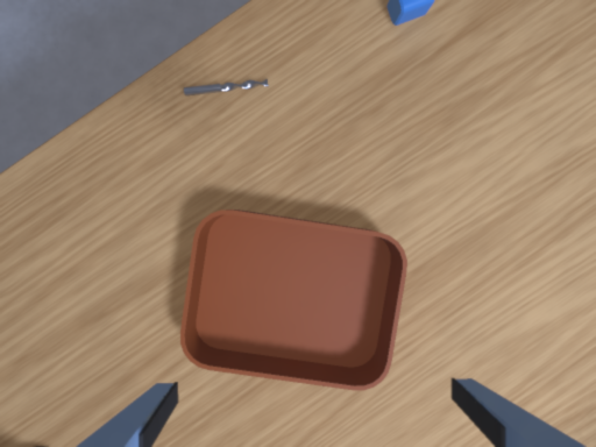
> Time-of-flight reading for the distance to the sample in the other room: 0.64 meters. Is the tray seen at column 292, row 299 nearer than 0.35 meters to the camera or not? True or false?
false
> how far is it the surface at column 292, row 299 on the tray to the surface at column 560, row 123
About 0.364 meters apart.
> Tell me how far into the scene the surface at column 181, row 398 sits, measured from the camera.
Approximately 0.425 meters.
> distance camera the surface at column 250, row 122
It's roughly 0.412 meters from the lens.
